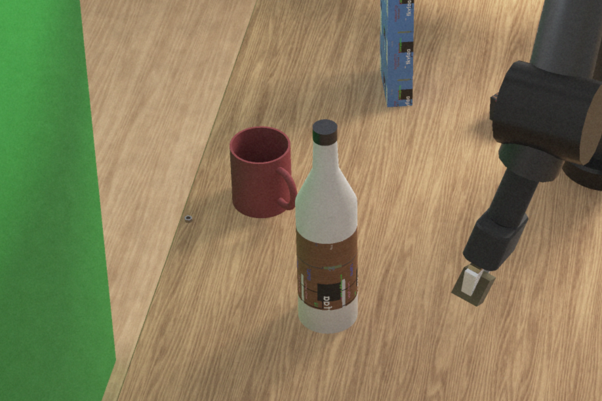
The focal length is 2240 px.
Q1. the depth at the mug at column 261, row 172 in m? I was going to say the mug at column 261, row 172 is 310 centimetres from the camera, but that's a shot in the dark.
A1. 2.95 metres

